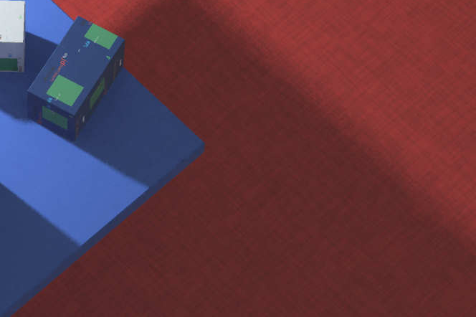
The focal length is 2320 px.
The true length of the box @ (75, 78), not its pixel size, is 0.5 ft.
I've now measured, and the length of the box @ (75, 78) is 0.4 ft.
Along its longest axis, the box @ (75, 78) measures 0.4 ft.
